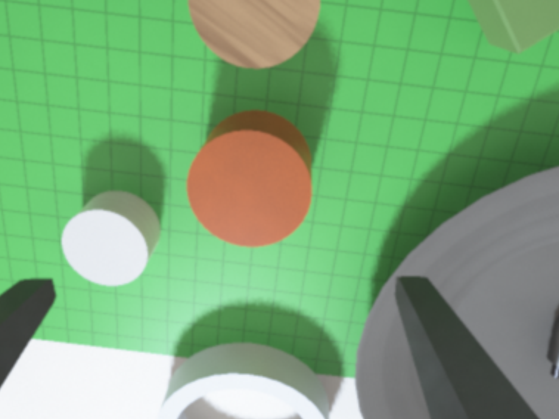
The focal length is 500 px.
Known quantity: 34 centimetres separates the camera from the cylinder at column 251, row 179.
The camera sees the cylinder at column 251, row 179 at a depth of 34 centimetres.
